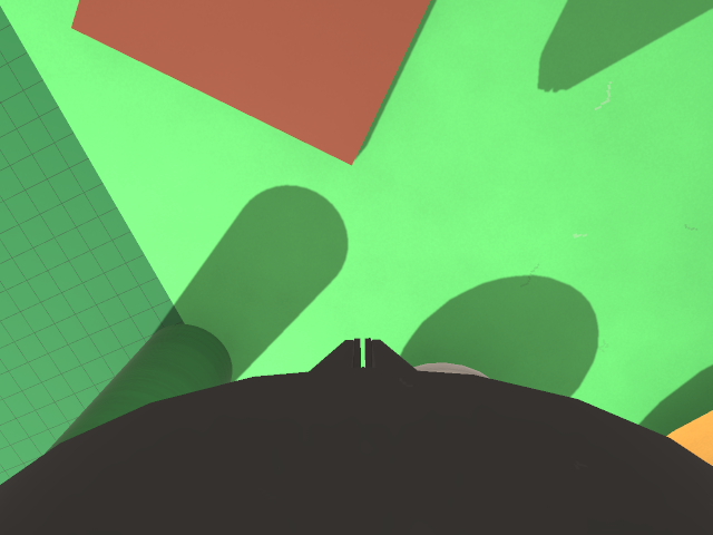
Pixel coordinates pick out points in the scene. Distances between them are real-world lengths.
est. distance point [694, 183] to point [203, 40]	162 mm
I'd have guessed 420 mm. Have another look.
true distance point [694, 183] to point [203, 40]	162 mm
